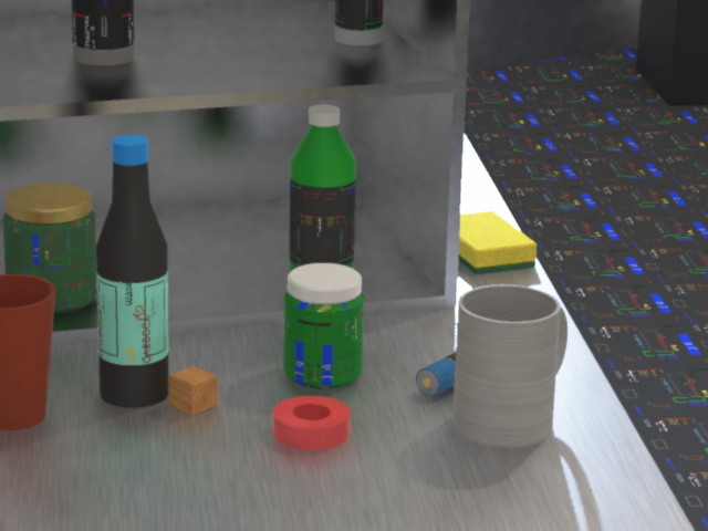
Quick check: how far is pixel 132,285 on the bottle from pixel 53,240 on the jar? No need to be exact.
roughly 19 centimeters
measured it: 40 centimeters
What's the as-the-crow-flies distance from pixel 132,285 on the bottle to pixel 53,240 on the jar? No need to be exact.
40 centimeters
